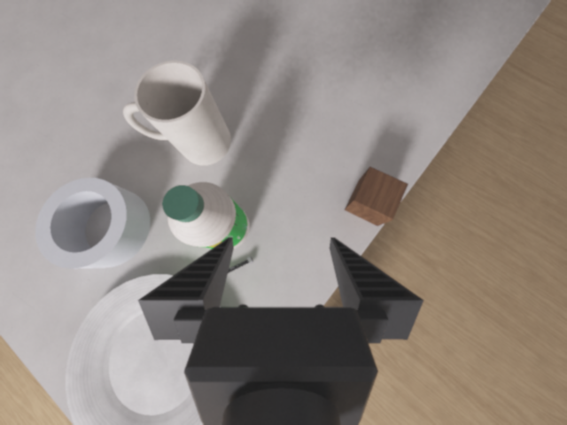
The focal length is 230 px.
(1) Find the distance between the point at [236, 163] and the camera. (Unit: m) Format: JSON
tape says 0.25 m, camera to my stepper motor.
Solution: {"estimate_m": 0.338}
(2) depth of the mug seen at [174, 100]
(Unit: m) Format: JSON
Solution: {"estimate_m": 0.298}
